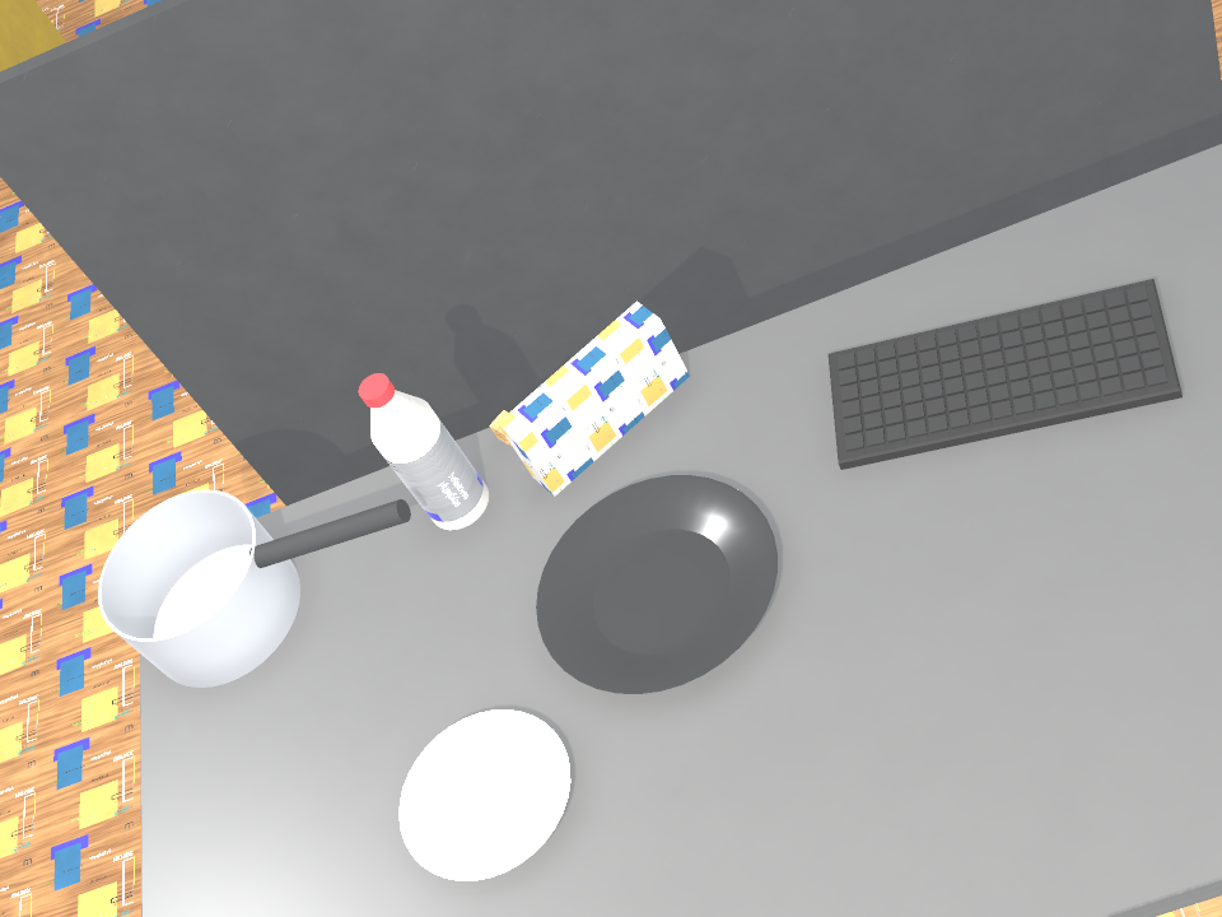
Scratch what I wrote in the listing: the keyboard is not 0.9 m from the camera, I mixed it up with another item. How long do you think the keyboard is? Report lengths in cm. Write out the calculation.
Distance from the camera ≈ 163.3 cm
Opposite edges: (834, 409), (1168, 338)
Apparent size = sqrt((1168 - 834)^2 + (409 - 338)^2) = 341 px
Focal length ≈ 1820 px
Actual size = distance from the camera * apparent size / focal length = 163.3 * 341 / 1820 = 30.6 cm
